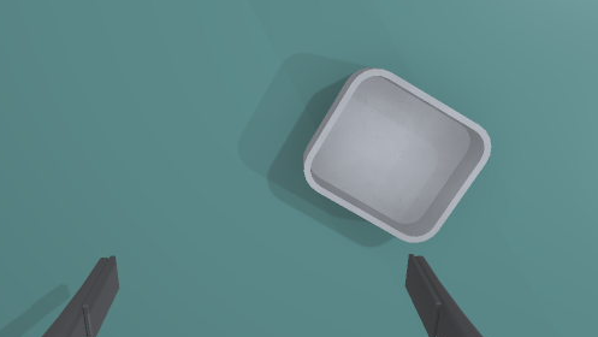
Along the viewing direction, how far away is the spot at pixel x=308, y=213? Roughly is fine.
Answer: 37 centimetres
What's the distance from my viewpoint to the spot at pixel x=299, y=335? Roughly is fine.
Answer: 39 centimetres
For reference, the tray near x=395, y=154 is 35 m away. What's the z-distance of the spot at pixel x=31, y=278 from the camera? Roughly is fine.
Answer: 38 centimetres
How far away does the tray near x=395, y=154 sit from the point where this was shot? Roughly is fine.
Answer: About 35 centimetres, going by the photo. Is 35 m a typo?
